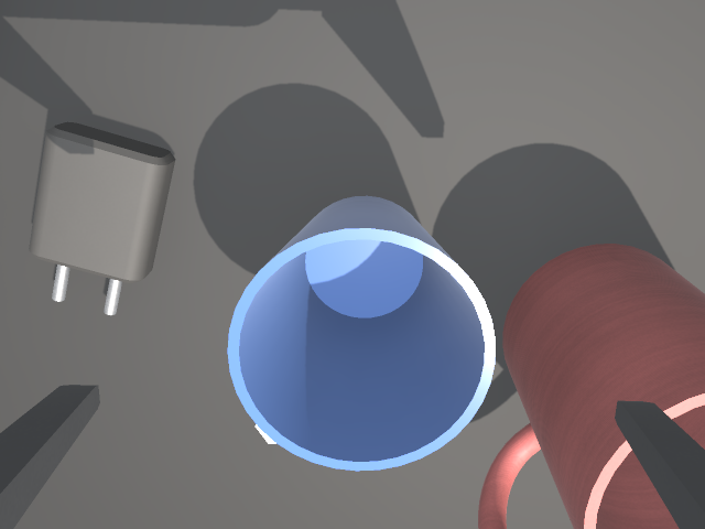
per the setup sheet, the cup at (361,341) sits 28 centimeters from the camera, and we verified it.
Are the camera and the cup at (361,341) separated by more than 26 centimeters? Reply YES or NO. YES
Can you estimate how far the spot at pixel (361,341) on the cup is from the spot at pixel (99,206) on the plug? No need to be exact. 11 centimeters
